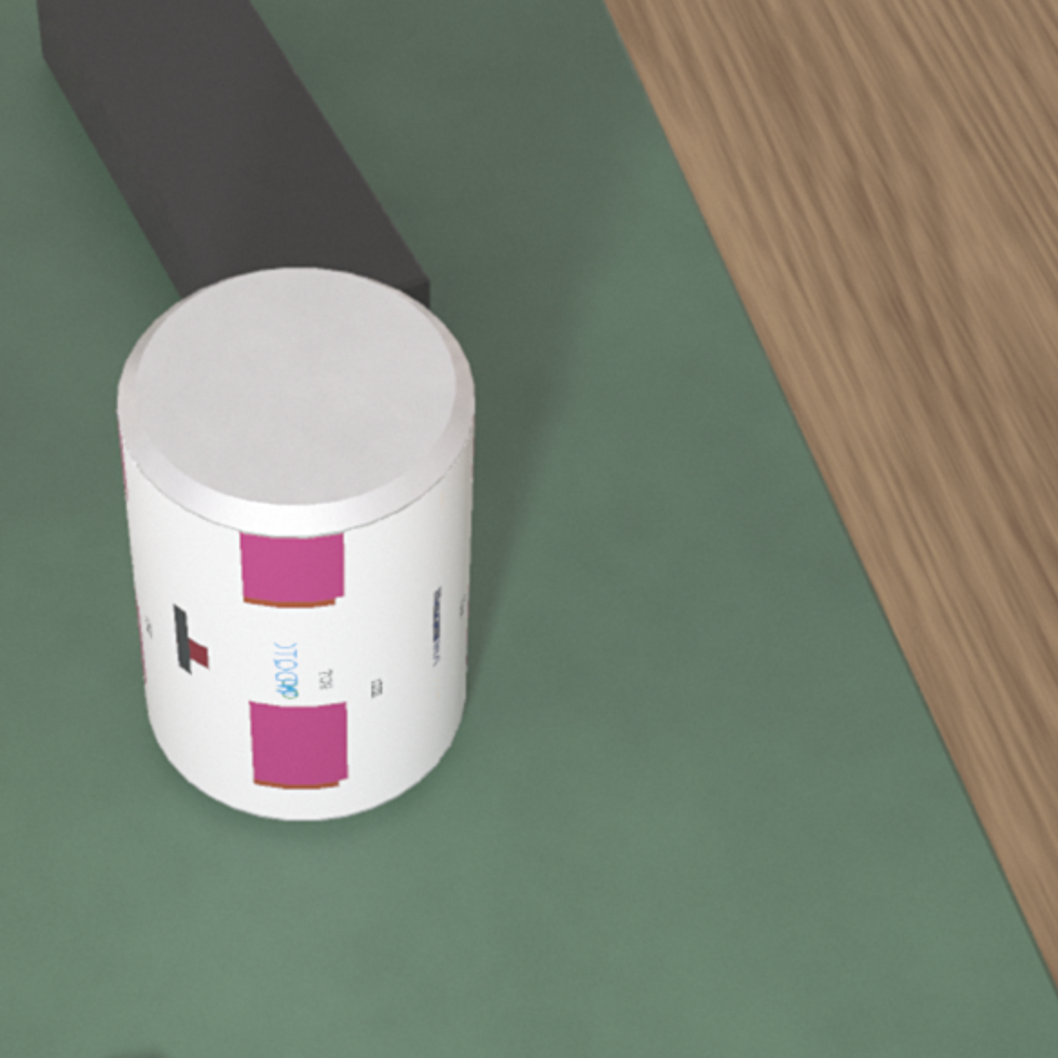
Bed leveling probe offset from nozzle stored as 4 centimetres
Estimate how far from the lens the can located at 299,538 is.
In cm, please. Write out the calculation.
Actual size ≈ 7.2 cm
Edge pixels: (131, 544), (470, 544)
Size in the image = 470 - 131 = 339 px
Focal length ≈ 3130 px
Depth = focal length · actual size / size in the image = 3130 · 7.2 / 339 = 66.5 cm
